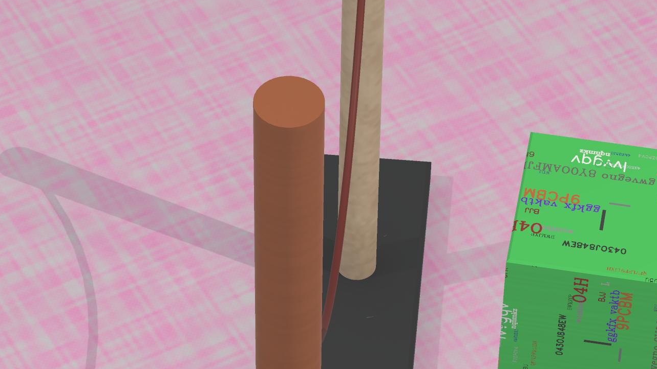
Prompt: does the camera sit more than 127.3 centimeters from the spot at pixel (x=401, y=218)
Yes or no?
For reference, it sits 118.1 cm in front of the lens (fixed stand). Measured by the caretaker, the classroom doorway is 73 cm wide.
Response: no

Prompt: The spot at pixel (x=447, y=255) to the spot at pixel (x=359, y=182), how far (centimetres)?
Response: 7.8 centimeters

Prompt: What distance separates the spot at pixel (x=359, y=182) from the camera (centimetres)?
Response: 112.1 centimeters

